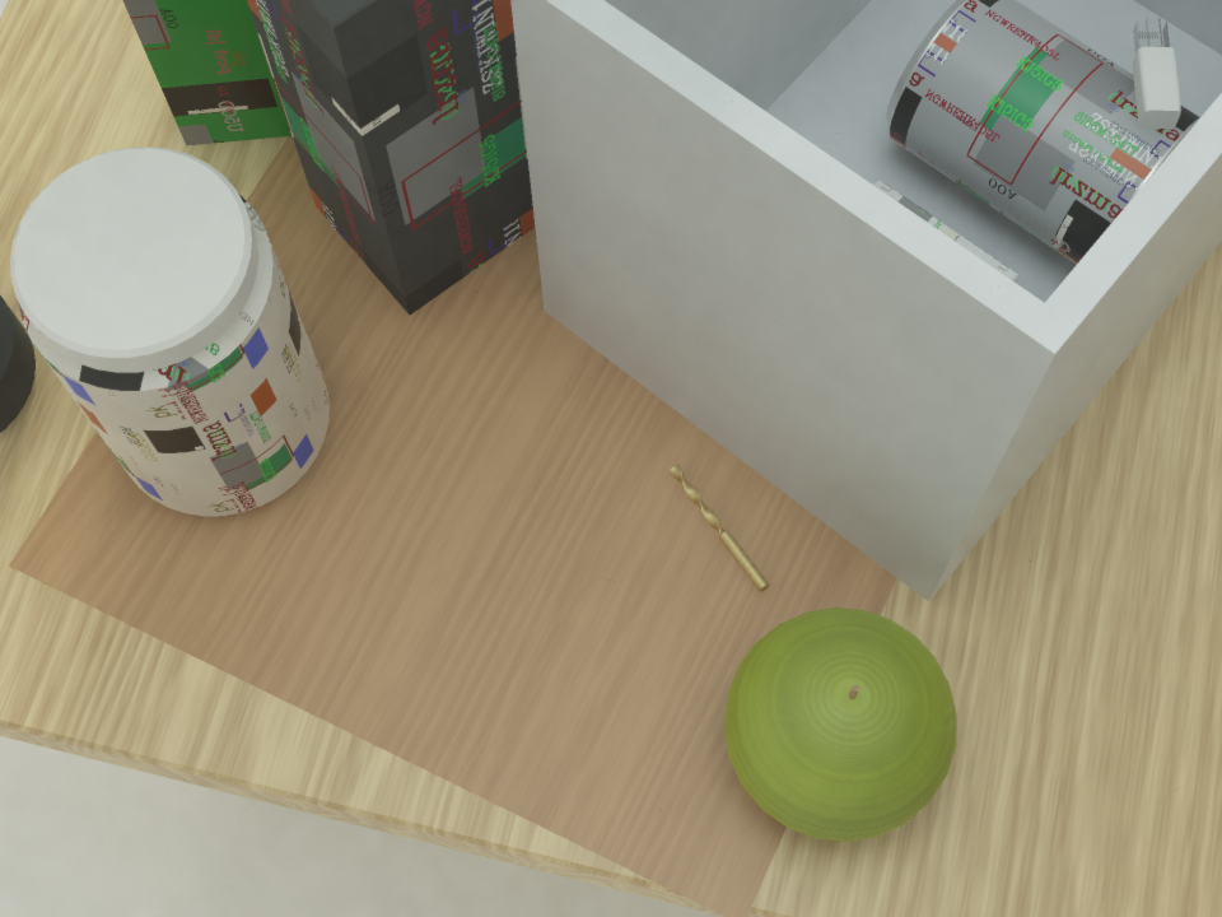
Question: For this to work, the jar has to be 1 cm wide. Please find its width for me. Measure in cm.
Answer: 8.6 cm

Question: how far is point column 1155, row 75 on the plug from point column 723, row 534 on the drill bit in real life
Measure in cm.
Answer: 24.2 cm

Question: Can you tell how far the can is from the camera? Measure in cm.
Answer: 67.4 cm

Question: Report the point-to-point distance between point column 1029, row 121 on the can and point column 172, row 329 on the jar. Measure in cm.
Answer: 34 cm

